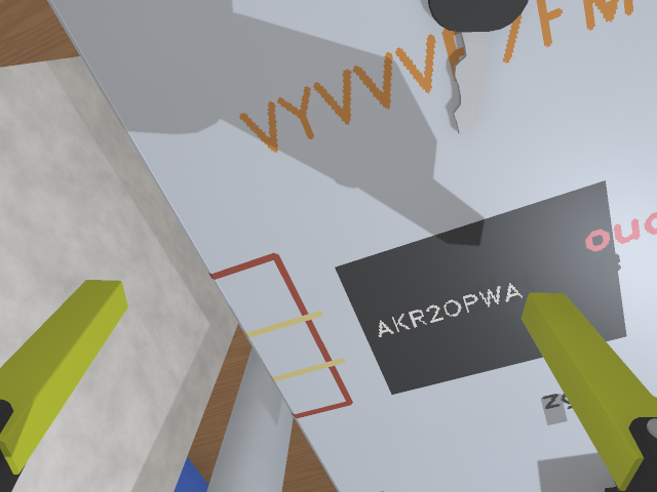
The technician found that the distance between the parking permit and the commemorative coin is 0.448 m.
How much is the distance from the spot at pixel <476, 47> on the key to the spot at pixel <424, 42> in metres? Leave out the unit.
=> 0.013
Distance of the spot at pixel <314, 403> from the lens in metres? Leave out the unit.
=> 0.17
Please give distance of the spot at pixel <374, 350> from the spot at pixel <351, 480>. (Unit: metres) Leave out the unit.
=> 0.071
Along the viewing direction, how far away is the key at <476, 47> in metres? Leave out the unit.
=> 0.11
